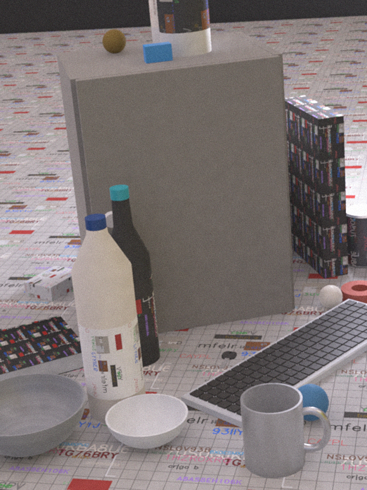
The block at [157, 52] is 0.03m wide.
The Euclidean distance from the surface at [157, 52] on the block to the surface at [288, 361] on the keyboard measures 0.53m.
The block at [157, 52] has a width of 0.03m.
